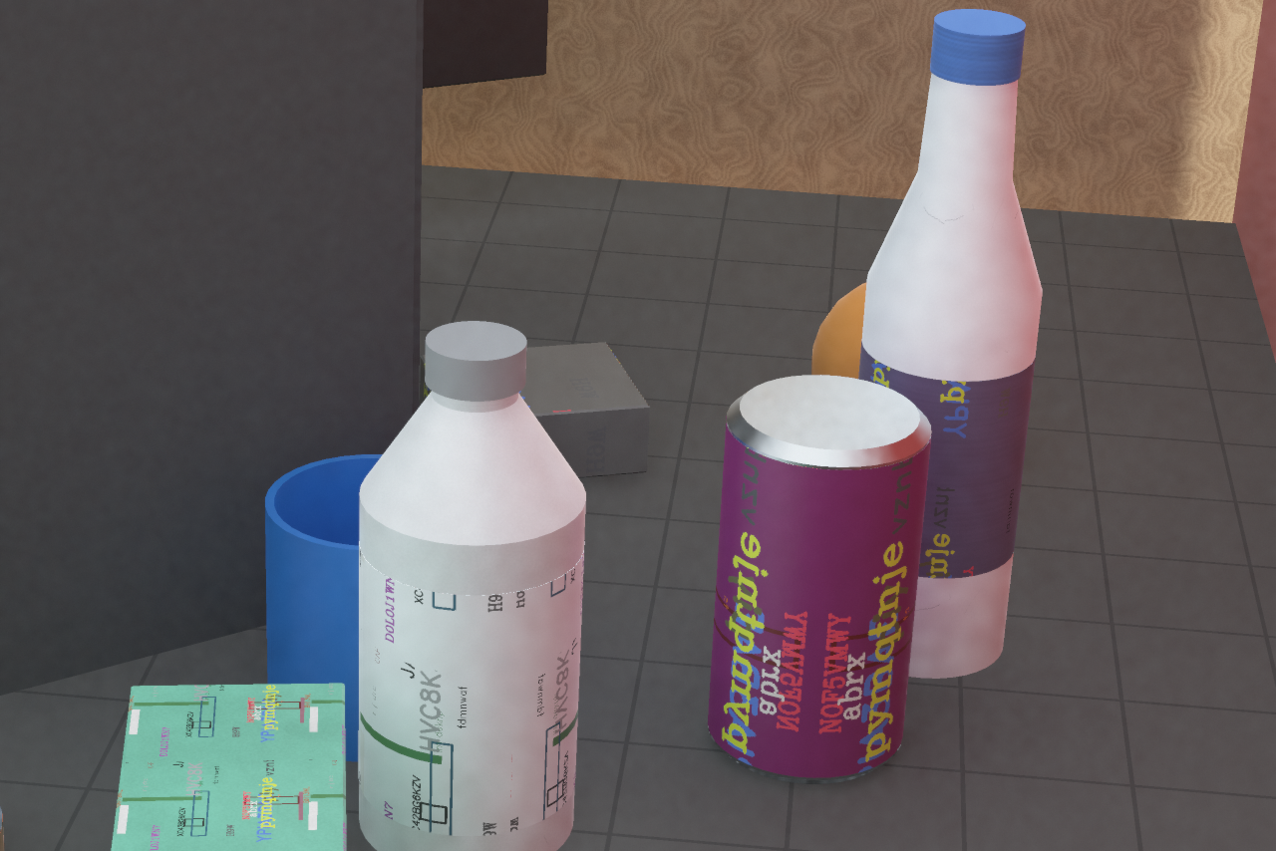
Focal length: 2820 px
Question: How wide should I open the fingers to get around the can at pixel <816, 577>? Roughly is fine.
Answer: about 6 cm

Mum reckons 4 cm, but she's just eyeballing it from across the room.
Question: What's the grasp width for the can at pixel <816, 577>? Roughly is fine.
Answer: about 6 cm

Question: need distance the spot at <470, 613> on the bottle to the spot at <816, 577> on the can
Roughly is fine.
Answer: about 12 cm

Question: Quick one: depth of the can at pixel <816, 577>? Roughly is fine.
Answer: about 89 cm

